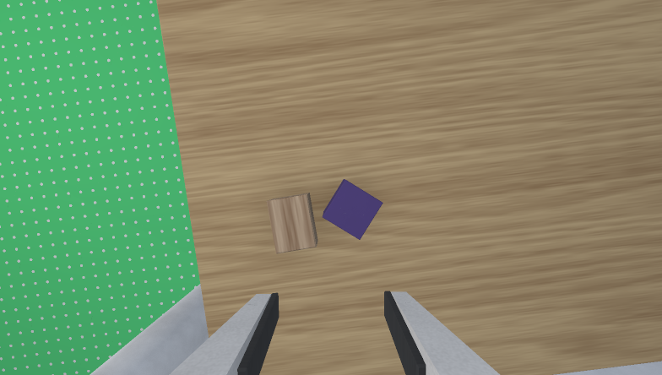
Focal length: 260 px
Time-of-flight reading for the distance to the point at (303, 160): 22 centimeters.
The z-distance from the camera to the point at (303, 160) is 22 centimeters.
